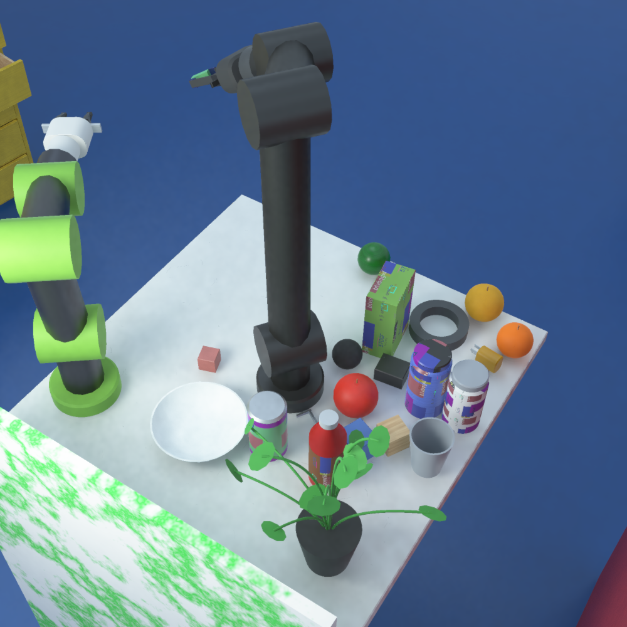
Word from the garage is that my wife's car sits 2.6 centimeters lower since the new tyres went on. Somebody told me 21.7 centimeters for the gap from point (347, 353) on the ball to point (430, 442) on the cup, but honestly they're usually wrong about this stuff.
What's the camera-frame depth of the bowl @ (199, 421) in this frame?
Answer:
159.6 centimeters
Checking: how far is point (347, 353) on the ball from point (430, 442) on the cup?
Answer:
22.5 centimeters
